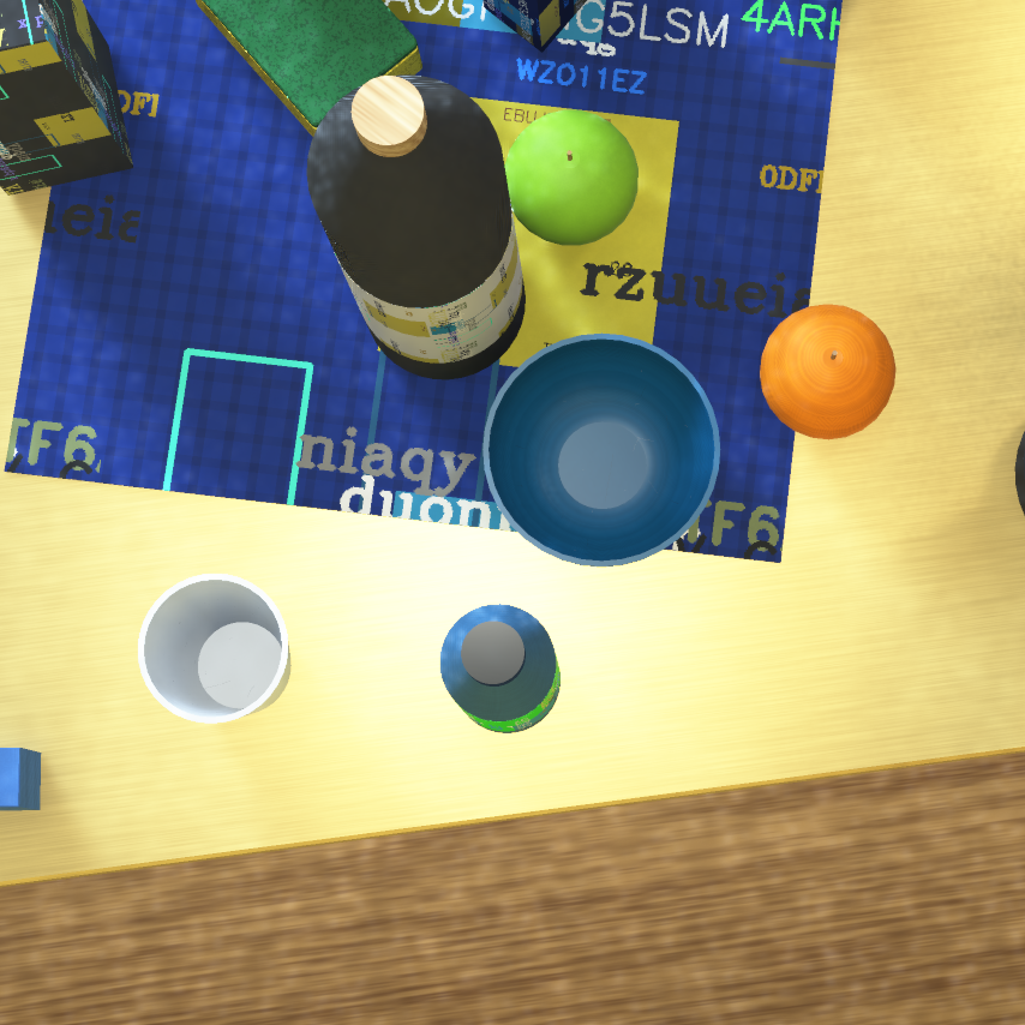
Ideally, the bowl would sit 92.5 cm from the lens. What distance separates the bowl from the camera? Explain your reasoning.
Actual size ≈ 12.2 cm
Opposite edges: (518, 367), (683, 532)
Apparent size = √((683 − 518)² + (532 − 367)²) = 233 px
Focal length ≈ 2330 px
Depth = focal length × actual size / apparent size = 2330 × 12.2 / 233 = 122.0 cm
